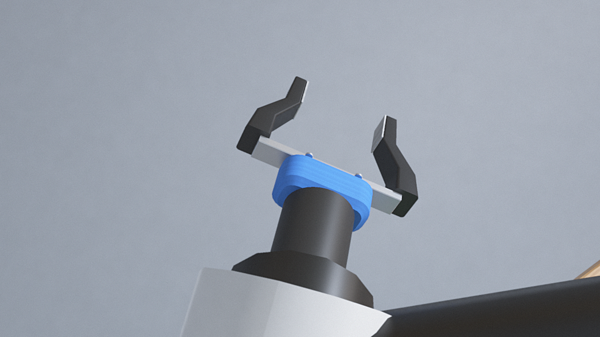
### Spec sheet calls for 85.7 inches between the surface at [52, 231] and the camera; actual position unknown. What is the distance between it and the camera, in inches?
Around 65.6 inches.

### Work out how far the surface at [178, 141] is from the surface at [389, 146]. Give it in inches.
Around 50.1 inches.

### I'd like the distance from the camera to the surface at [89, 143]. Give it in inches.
Around 67.7 inches.

